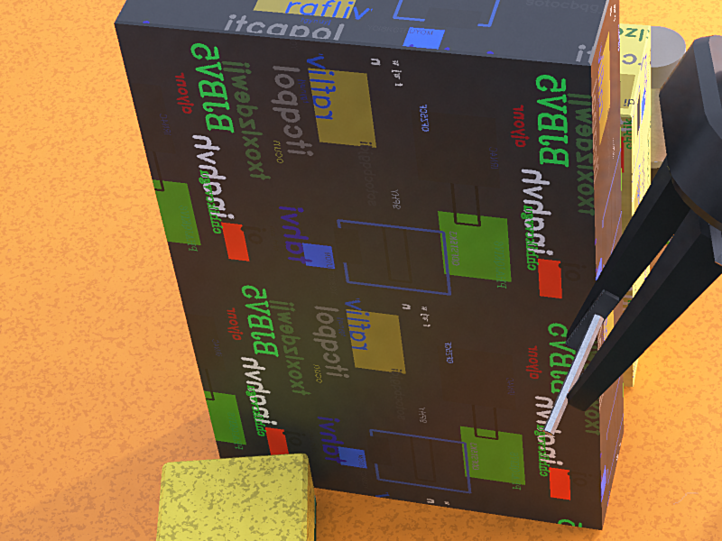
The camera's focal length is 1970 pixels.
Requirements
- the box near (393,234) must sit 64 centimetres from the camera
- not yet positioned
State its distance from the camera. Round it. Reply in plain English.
In camera coordinates, the box near (393,234) has a depth of 77 centimetres.
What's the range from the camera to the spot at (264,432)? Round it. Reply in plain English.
Along the camera's viewing axis, the spot at (264,432) is 89 centimetres out.
